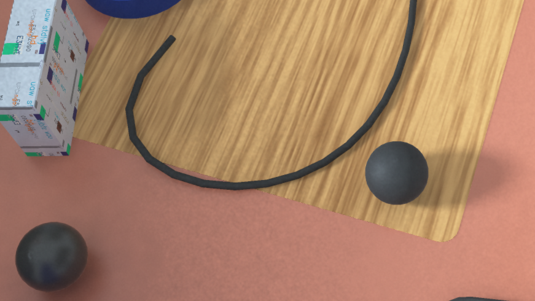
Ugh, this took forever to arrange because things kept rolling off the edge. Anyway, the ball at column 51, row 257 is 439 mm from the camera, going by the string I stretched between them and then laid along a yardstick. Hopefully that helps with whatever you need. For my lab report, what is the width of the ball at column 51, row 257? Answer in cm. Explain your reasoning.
Distance from the camera ≈ 43.9 cm (your figure)
Edges: (15, 256), (87, 256)
Size in the image = 87 − 15 = 72 px
Focal length ≈ 960 px
Actual size = distance from the camera × size in the image ÷ focal length = 43.9 × 72 ÷ 960 = 3.3 cm
